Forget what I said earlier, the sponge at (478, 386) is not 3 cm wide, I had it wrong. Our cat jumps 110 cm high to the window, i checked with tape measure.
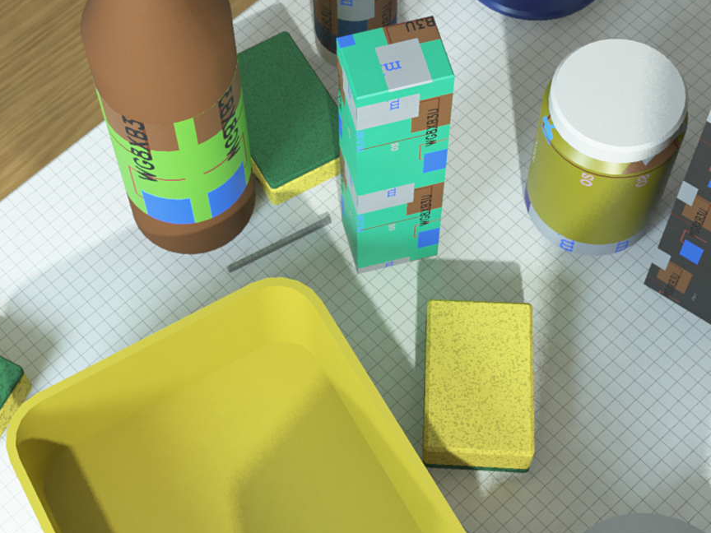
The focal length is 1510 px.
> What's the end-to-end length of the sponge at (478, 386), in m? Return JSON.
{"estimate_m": 0.092}
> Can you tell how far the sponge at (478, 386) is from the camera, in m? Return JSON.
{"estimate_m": 0.812}
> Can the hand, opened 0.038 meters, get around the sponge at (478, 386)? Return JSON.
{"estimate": false}
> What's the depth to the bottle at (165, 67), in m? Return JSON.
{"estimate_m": 0.727}
